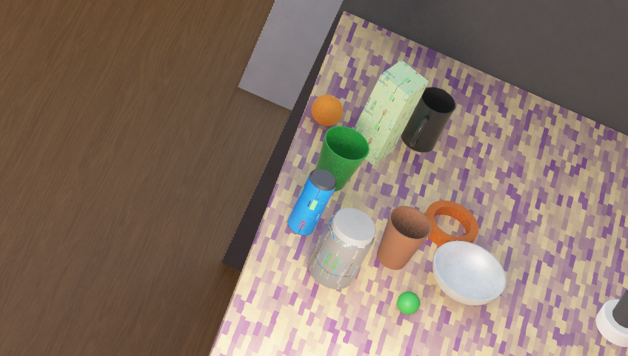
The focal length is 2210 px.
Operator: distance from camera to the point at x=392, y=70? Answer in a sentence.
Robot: Seen from the camera, the point at x=392, y=70 lies at a depth of 4.21 m.
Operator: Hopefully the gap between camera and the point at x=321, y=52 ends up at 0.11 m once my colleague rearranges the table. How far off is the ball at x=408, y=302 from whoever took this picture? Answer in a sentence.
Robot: The ball at x=408, y=302 is at a depth of 4.02 m.
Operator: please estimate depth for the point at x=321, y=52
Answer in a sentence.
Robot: The point at x=321, y=52 sits 4.69 m from the camera.
